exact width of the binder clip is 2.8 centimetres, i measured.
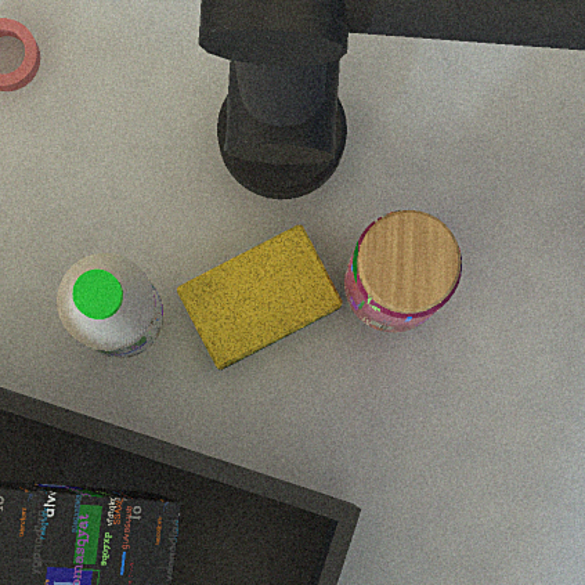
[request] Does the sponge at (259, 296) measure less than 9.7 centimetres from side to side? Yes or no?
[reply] yes
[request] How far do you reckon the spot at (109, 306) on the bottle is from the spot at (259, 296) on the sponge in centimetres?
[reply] 15.8 centimetres
